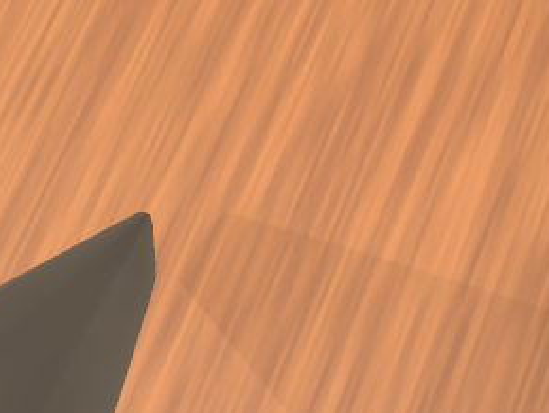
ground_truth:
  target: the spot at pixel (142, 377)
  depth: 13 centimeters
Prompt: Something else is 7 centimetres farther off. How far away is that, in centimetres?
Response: 20 centimetres

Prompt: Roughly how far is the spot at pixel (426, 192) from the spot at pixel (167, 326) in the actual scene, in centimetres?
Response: roughly 5 centimetres

